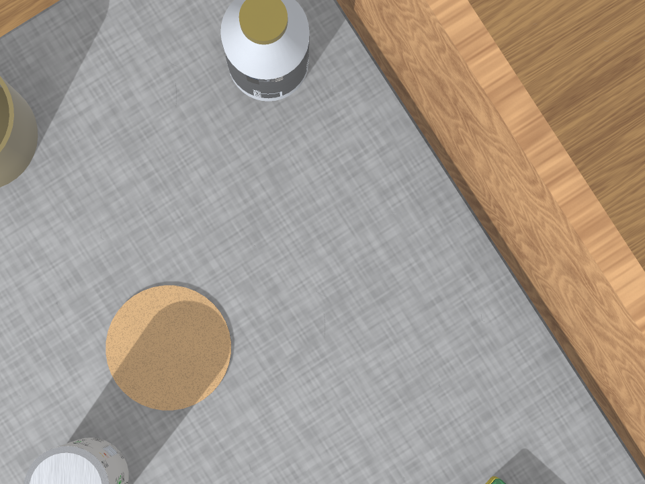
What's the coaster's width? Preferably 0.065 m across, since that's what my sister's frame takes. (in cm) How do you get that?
Depth ≈ 125.4 cm
Opposite edges: (105, 347), (230, 347)
Size in the image = 230 - 105 = 125 px
Focal length ≈ 1800 px
True size = depth * size in the image / focal length = 125.4 * 125 / 1800 = 8.7 cm
